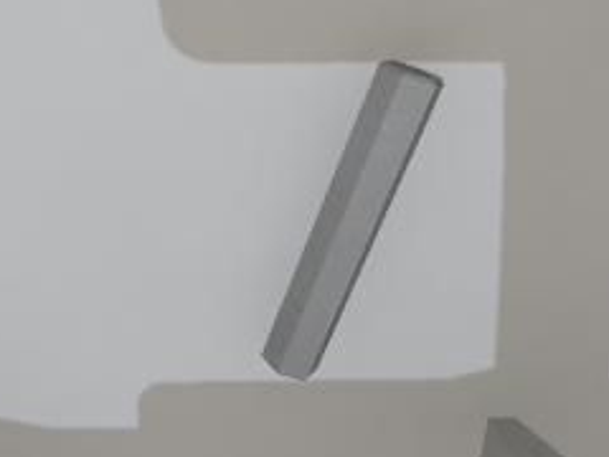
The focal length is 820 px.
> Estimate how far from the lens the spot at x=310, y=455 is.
About 12.6 centimeters from the camera.
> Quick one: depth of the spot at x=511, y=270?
Roughly 11.7 centimeters from the viewpoint.
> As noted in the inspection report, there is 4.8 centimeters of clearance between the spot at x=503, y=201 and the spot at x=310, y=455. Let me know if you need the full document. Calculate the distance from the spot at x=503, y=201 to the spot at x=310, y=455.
4.8 centimeters
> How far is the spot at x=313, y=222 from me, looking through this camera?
Depth: 11.1 centimeters.
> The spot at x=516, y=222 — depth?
11.5 centimeters from the camera.
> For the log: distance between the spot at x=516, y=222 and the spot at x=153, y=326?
5.2 centimeters
